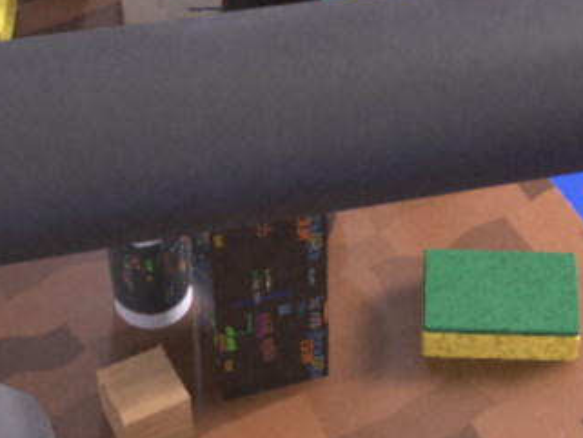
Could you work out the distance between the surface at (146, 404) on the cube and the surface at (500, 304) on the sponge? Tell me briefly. Estimated: 23.2 cm.
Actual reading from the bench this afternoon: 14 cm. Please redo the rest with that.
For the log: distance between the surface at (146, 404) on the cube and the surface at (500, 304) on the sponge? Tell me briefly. I'll go with the given 14 cm.
